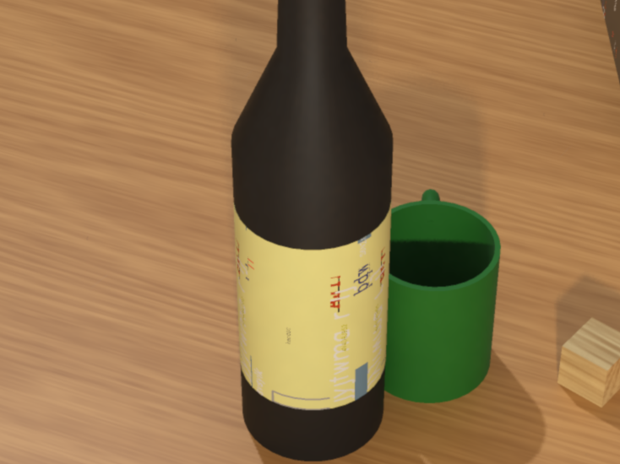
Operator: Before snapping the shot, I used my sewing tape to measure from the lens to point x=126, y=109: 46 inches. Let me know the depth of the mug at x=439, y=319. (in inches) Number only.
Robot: 36.7
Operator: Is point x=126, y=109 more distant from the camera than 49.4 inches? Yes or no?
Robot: No
